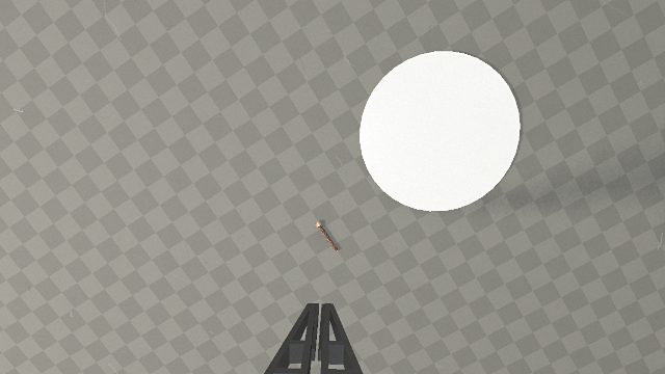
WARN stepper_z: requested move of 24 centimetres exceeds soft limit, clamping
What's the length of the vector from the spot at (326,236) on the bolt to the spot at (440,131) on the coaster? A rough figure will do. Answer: About 10 centimetres
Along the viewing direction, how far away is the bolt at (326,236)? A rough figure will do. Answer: About 25 centimetres
